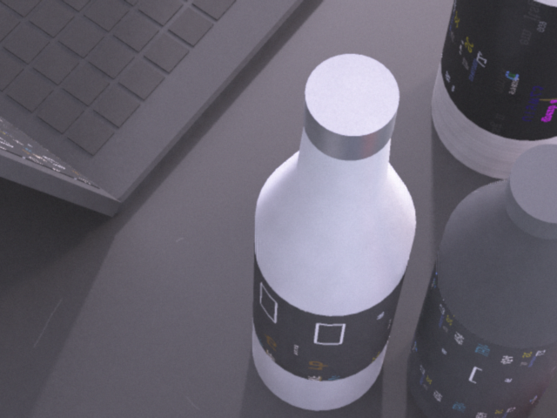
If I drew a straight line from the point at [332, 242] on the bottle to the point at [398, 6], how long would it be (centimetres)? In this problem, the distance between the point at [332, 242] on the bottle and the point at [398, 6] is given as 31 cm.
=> 31
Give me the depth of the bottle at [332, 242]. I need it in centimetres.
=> 63
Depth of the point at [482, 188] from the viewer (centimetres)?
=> 67
